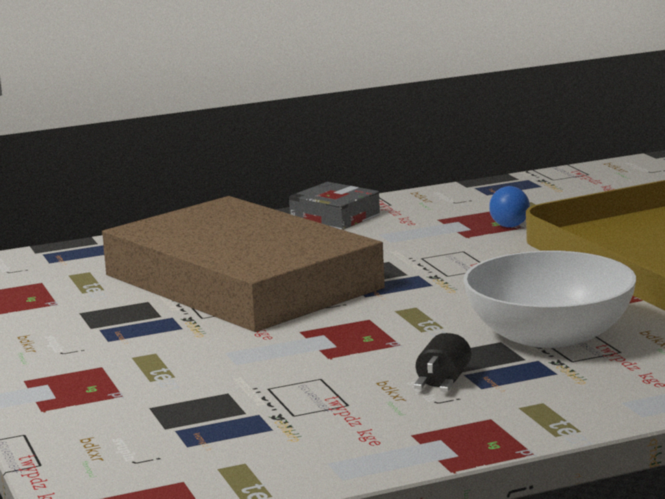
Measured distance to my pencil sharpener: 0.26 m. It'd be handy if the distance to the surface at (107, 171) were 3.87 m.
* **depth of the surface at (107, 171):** 5.6 m
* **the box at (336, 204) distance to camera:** 1.79 m
